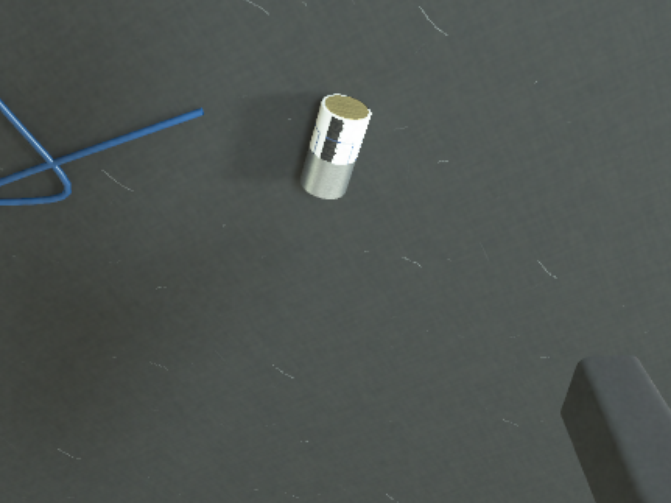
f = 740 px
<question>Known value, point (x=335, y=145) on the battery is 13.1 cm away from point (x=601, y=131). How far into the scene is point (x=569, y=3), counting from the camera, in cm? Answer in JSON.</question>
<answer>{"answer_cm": 31.3}</answer>
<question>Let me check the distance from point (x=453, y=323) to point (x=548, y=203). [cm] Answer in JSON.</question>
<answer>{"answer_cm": 9.4}</answer>
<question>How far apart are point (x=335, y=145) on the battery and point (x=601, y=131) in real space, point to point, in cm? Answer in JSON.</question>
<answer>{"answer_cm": 13.1}</answer>
